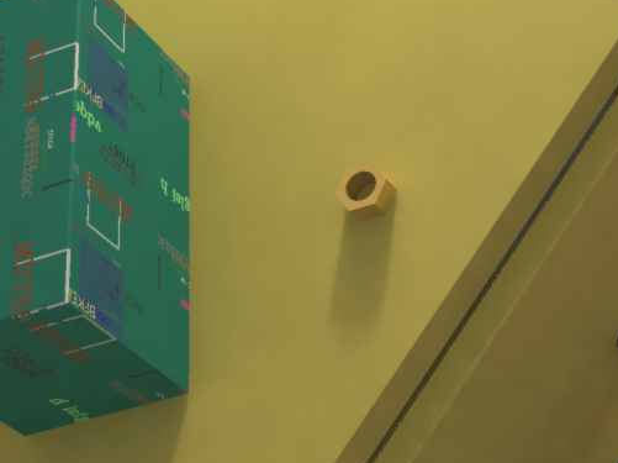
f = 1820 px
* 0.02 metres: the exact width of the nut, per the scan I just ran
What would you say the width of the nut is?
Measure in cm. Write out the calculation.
Physical span = 2.0 cm (given)
Answer: 2.0 cm
